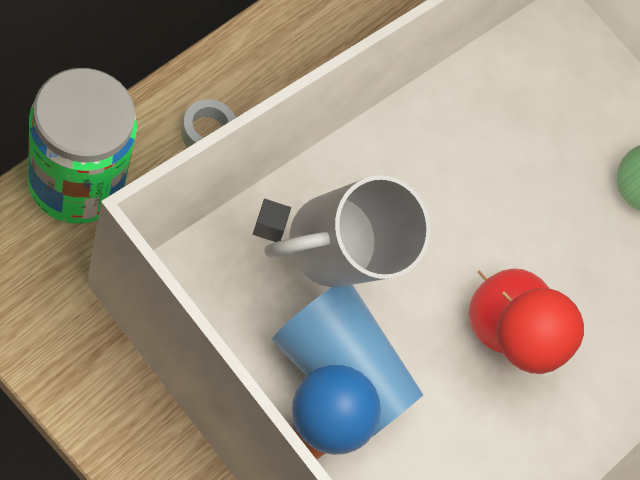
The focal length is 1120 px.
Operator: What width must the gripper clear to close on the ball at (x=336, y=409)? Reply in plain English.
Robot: Edge to edge, the ball at (x=336, y=409) spans 6.5 centimeters.
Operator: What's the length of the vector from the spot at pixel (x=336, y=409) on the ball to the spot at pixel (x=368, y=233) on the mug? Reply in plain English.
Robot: The Euclidean distance from the spot at pixel (x=336, y=409) on the ball to the spot at pixel (x=368, y=233) on the mug measures 15.4 centimeters.
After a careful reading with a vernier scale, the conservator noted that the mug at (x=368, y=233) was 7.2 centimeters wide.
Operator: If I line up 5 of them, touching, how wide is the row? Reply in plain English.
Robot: That comes to 36 centimeters.
